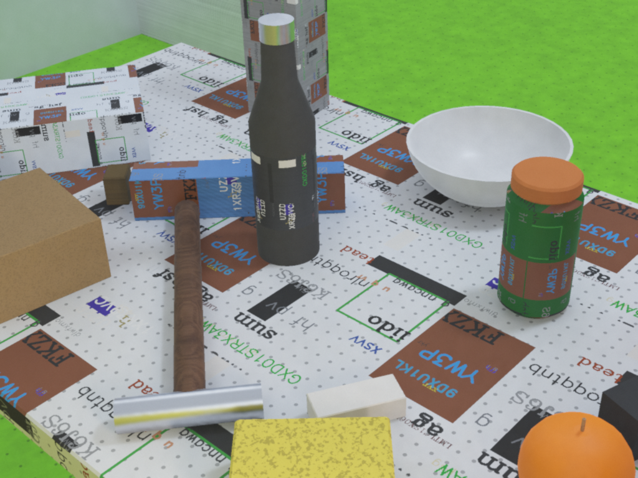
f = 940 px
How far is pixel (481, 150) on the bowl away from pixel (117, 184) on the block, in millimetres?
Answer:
Roughly 396 mm.
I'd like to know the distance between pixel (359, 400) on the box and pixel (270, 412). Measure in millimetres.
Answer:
Roughly 72 mm.
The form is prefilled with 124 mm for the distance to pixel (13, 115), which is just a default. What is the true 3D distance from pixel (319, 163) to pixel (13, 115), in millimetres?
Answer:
Roughly 354 mm.
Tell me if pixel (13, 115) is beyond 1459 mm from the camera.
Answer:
No.
